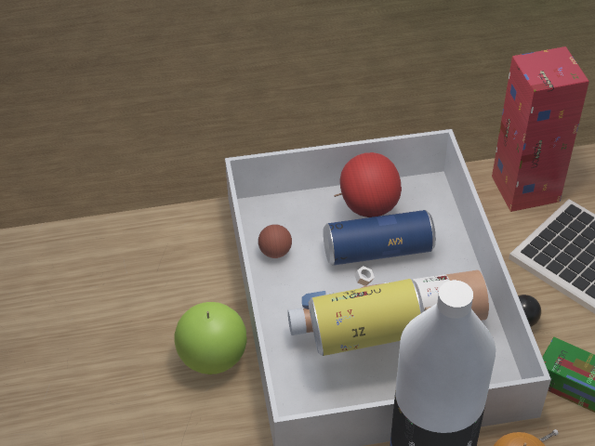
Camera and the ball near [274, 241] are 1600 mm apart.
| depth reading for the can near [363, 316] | 1410 mm. |
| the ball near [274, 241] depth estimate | 1600 mm. |
